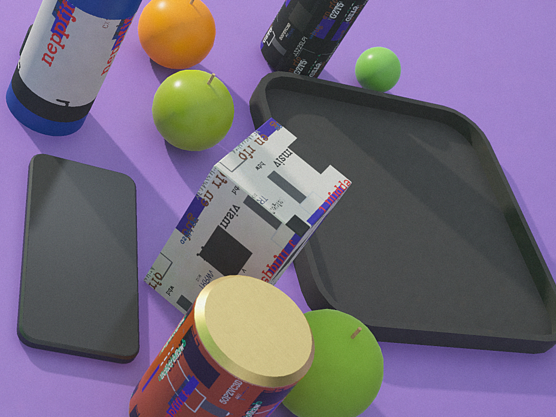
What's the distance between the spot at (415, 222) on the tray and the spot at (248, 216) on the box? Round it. 28 centimeters
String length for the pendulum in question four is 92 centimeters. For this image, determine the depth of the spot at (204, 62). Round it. 91 centimeters
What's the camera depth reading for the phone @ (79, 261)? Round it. 69 centimeters
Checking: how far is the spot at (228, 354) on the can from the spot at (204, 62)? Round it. 40 centimeters
